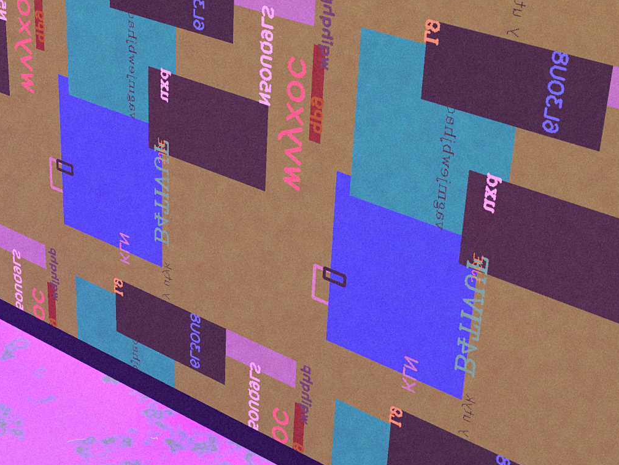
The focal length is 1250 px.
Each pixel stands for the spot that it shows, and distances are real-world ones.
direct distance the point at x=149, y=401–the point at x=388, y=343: 38.1 centimetres
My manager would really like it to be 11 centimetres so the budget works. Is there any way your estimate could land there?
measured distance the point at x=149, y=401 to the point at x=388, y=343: 38.1 centimetres
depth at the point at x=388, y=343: 41 centimetres
